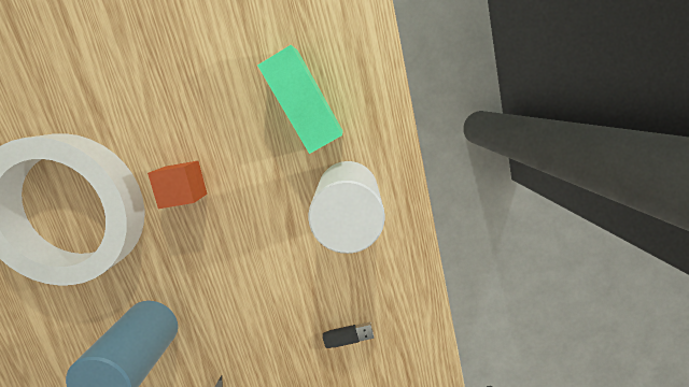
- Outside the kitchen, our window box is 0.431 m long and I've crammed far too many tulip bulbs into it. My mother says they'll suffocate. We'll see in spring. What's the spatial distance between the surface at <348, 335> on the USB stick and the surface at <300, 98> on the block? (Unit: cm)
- ~18 centimeters
